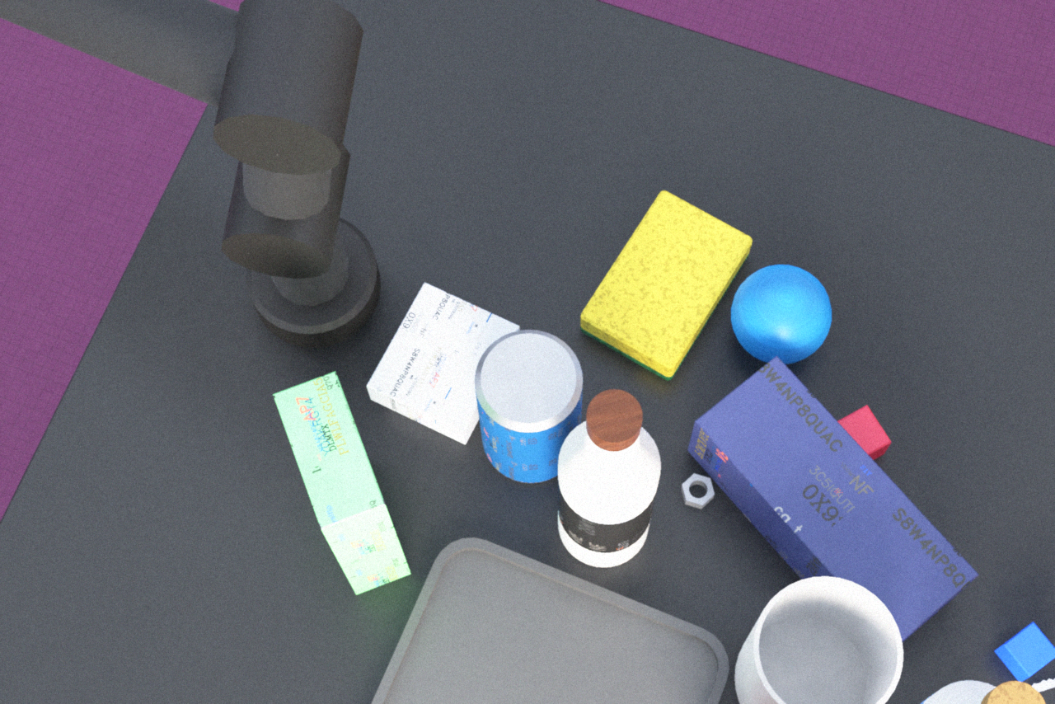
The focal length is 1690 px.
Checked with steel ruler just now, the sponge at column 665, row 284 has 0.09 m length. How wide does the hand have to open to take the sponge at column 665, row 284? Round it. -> 0.06 m
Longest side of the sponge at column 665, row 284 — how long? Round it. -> 0.09 m.
